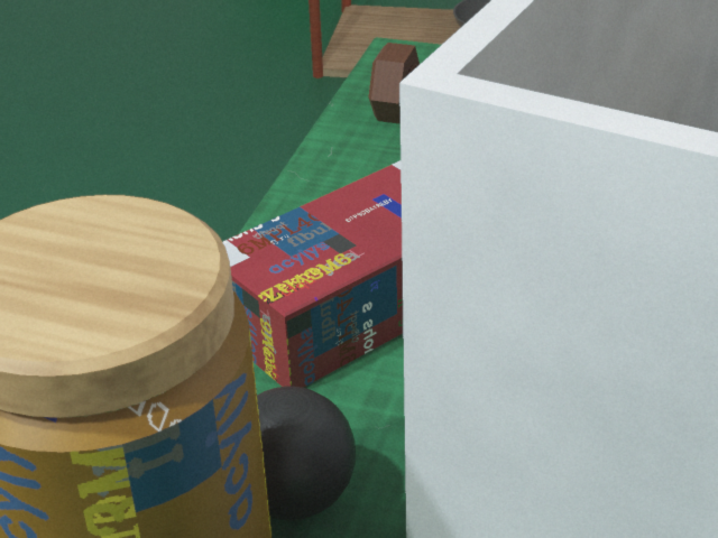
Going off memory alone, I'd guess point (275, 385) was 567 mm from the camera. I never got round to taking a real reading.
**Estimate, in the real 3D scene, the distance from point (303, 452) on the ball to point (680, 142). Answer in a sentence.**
Between point (303, 452) on the ball and point (680, 142), the distance is 170 mm.

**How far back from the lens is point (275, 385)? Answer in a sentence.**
The depth of point (275, 385) is 437 mm.

